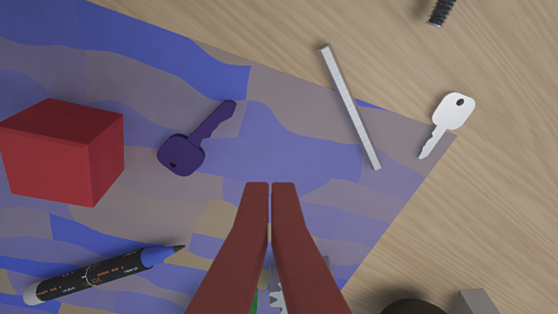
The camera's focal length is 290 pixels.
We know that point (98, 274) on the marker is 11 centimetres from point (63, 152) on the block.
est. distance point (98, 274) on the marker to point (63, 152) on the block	11 centimetres
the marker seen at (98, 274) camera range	18.6 centimetres
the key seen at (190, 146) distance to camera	14.9 centimetres
